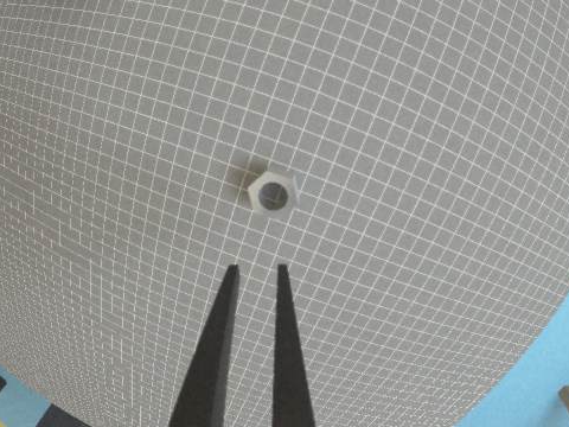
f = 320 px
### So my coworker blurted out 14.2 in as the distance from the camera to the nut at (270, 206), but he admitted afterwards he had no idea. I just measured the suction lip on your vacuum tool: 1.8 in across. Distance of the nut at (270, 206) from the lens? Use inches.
7.3 in

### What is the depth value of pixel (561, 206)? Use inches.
6.8 in

